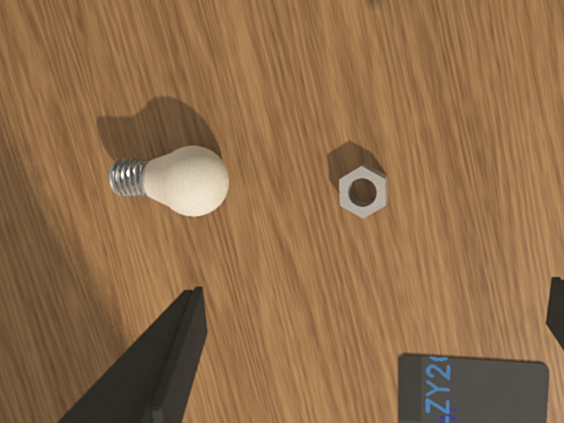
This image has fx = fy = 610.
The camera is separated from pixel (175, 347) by 11 cm.
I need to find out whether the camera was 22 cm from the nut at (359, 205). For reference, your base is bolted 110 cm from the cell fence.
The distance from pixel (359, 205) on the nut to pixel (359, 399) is 8 cm.
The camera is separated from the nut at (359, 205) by 21 cm.
